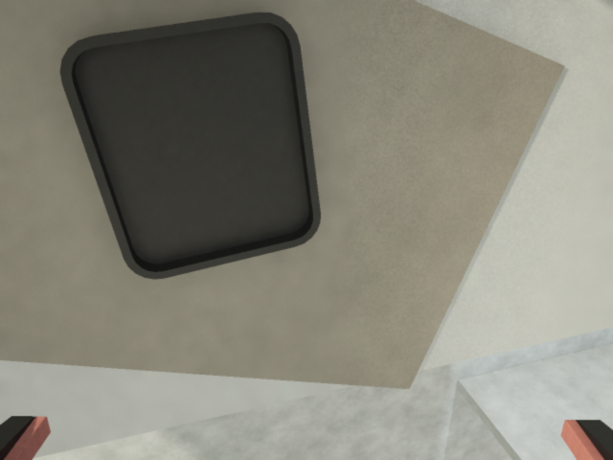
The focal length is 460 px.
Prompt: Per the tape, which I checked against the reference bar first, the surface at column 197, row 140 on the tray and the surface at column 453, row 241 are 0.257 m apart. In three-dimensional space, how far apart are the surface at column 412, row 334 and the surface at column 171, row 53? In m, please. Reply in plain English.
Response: Measured in 3D, the distance from the surface at column 412, row 334 to the surface at column 171, row 53 is 0.348 m.

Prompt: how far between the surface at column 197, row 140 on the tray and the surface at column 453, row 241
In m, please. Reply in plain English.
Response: Straight-line distance, the surface at column 197, row 140 on the tray to the surface at column 453, row 241: 0.257 m.

